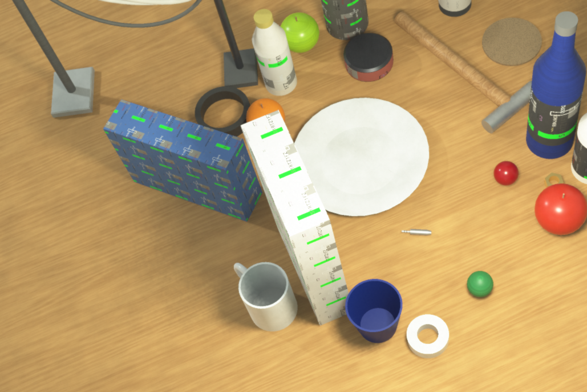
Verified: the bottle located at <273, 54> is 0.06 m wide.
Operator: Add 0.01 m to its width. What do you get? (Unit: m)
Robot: 0.07
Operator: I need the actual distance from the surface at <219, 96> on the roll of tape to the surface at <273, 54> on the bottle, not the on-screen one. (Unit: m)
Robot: 0.17
